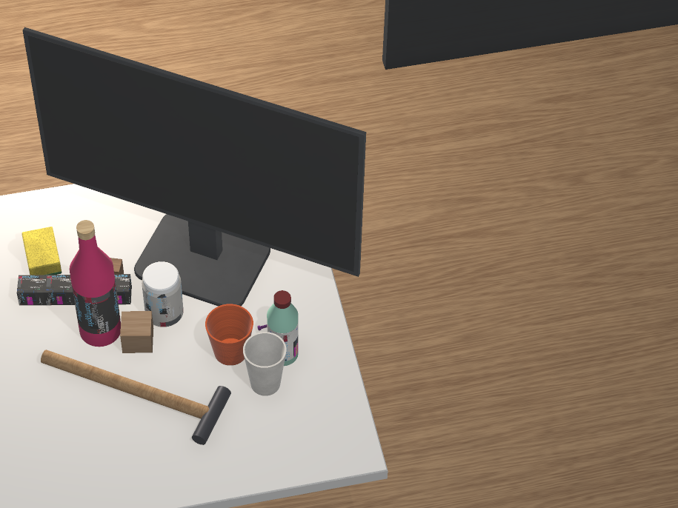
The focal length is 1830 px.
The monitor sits 3.19 metres from the camera.
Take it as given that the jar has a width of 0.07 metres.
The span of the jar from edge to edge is 0.07 metres.
